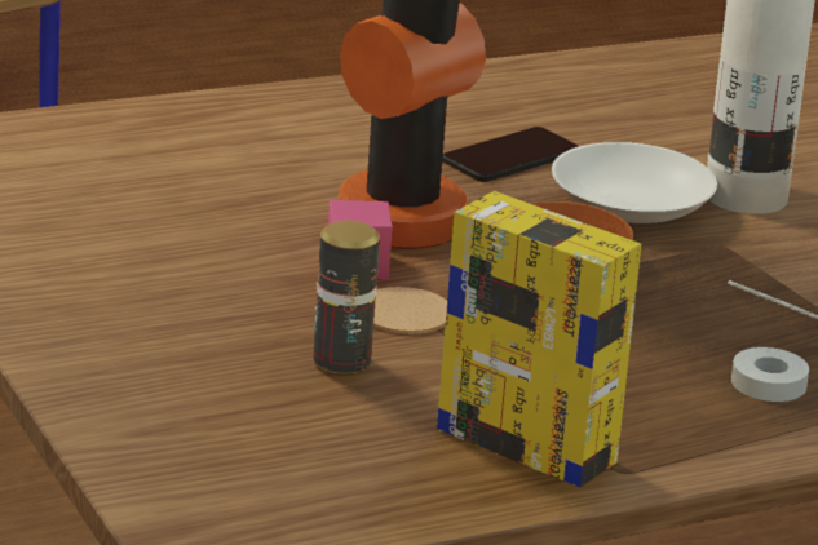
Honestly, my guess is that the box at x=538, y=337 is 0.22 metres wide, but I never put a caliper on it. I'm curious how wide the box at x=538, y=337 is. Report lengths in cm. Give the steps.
Distance from the camera ≈ 255.8 cm
Endpoints: (445, 329), (628, 349)
Span in the image = sqrt((628 - 445)^2 + (349 - 329)^2) = 184 px
Focal length ≈ 2990 px
Actual span = distance from the camera * span in the image / focal length = 255.8 * 184 / 2990 = 15.7 cm
